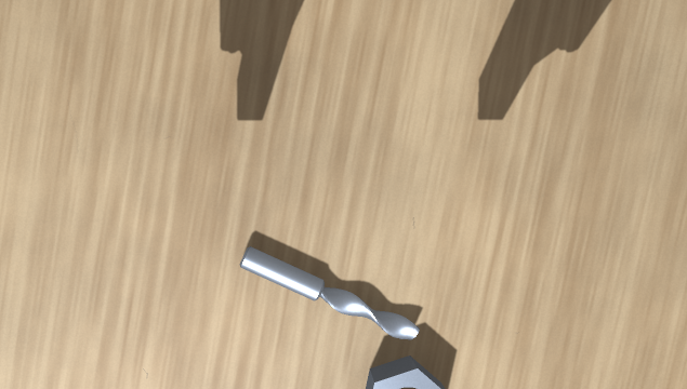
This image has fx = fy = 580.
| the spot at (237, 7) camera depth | 244mm |
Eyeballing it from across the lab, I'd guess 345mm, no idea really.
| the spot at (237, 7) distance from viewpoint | 244mm |
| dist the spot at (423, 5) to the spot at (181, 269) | 152mm |
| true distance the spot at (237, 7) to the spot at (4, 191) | 127mm |
